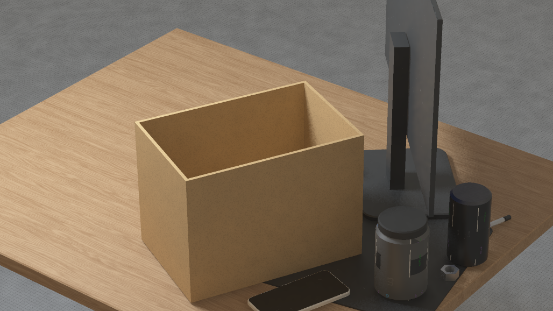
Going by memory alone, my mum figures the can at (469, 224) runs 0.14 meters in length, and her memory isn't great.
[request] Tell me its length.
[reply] It's 0.13 meters long.
